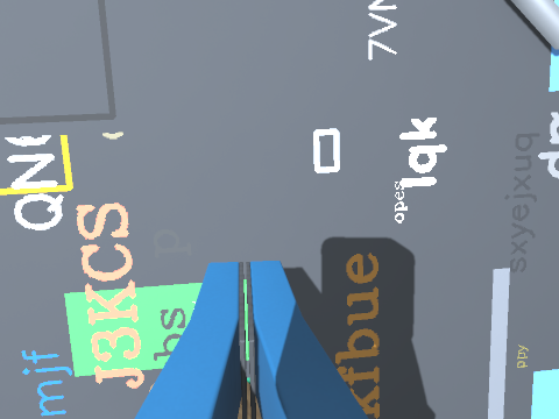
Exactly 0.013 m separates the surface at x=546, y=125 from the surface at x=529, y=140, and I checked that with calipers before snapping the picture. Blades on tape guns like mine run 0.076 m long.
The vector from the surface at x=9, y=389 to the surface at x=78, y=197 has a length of 0.115 m.
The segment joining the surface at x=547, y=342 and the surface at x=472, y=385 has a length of 0.054 m.
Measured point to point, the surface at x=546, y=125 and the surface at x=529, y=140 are 0.013 m apart.
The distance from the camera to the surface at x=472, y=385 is 0.224 m.
